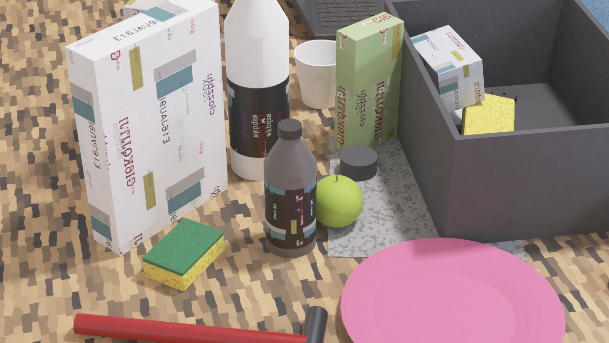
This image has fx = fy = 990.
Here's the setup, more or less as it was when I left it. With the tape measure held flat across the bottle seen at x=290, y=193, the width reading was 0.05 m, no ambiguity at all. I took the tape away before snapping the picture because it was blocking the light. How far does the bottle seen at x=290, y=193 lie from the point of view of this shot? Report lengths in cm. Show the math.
True size ≈ 5.0 cm (given)
Opposite edges: (264, 188), (316, 188)
Apparent size = 316 - 264 = 52 px
Depth = focal length × true size / apparent size = 990 × 5.0 / 52 = 95.2 cm
